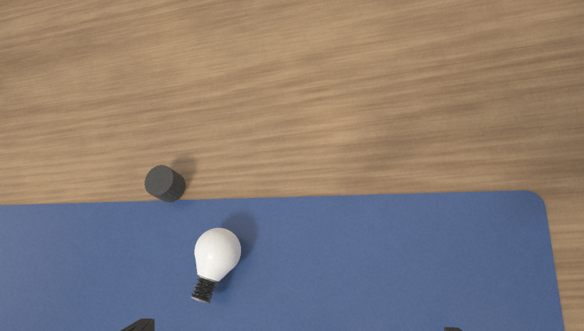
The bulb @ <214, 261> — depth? 26 cm
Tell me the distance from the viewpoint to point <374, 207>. 27.2 cm
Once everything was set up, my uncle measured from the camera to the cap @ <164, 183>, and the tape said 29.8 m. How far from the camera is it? Roughly 29.8 cm. The 29.8 m figure must have the wrong number or unit.
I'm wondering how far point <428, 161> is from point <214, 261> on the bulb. 14.5 cm
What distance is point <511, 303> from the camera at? 23.4 cm
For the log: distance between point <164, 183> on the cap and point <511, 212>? 21.8 cm
